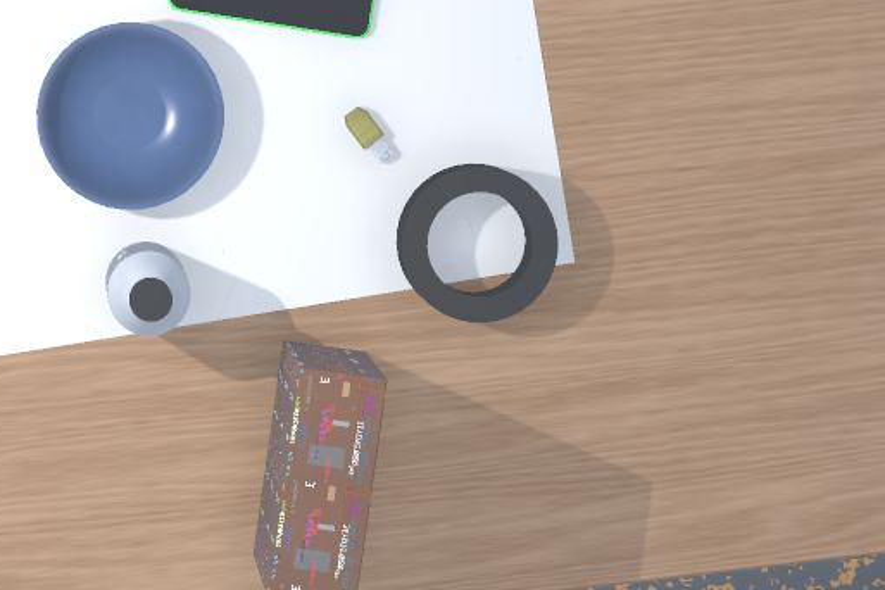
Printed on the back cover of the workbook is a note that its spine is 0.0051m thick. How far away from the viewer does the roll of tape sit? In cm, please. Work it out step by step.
Actual size ~ 11.6 cm
Opposite edges: (397, 243), (558, 243)
Size in the image = 558 - 397 = 161 px
Focal length ~ 4230 px
Depth = focal length * actual size / size in the image = 4230 * 11.6 / 161 = 304.8 cm
